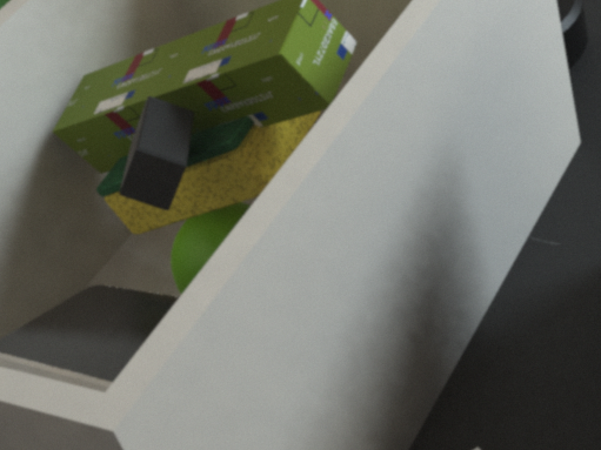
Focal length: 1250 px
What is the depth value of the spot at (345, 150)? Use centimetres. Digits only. 50.5
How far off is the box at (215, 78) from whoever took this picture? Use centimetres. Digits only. 60.8
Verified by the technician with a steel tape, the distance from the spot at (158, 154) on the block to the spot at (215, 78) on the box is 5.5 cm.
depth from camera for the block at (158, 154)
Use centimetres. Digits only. 58.8
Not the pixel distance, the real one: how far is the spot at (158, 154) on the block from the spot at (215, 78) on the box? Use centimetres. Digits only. 5.5
